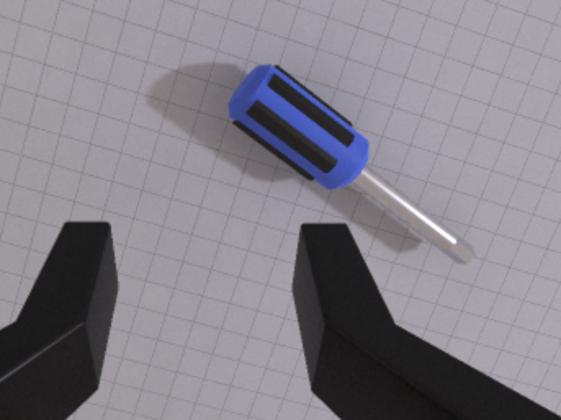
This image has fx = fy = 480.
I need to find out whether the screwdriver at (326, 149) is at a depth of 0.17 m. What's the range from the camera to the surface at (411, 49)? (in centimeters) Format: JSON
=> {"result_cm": 18.5}
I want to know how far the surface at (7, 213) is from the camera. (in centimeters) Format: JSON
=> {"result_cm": 17.1}
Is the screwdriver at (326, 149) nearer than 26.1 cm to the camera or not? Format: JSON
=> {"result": true}
